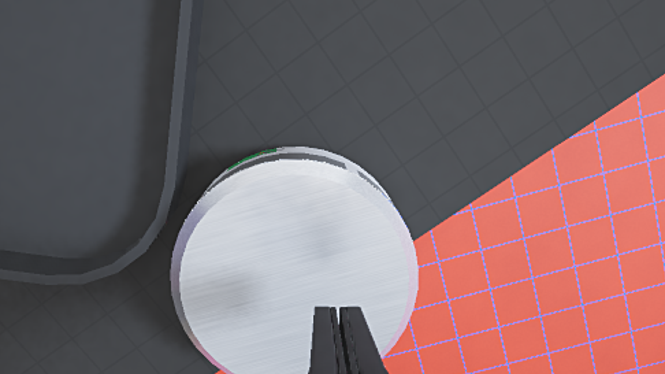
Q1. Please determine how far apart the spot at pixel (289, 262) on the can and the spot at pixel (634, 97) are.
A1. 14.6 cm.

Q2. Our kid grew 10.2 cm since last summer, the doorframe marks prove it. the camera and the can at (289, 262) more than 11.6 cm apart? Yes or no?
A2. Yes.

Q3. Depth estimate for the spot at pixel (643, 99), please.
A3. 21.1 cm.

